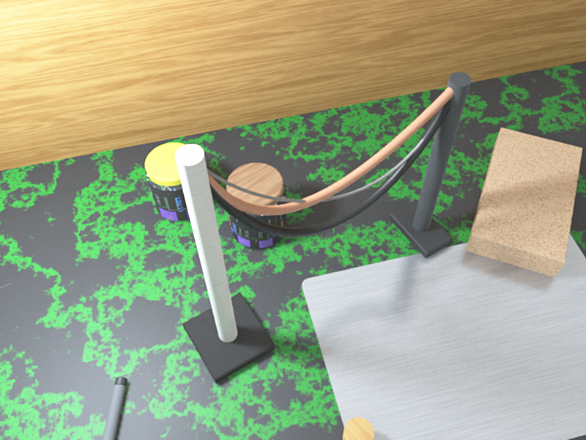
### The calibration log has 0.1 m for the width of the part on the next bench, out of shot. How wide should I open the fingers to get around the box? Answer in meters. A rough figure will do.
0.13

